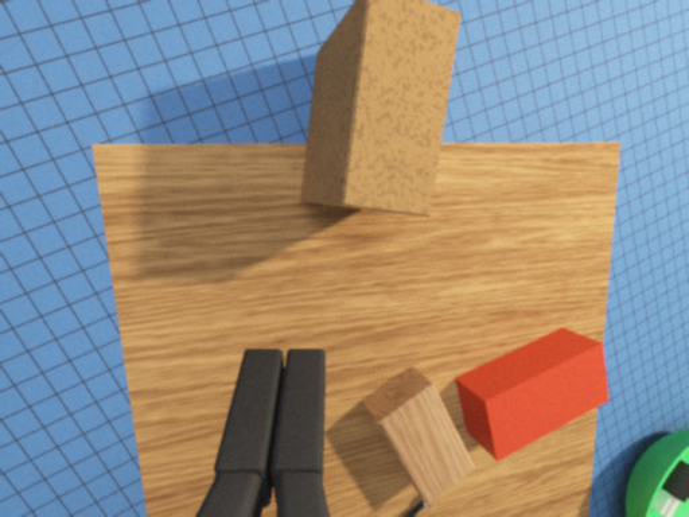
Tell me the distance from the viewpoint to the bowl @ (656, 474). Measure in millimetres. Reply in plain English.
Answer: The bowl @ (656, 474) has a depth from the camera of 244 mm.
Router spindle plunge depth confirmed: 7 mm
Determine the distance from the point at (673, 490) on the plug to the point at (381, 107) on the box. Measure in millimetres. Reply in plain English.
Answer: As the crow flies, the point at (673, 490) on the plug to the point at (381, 107) on the box is 338 mm.
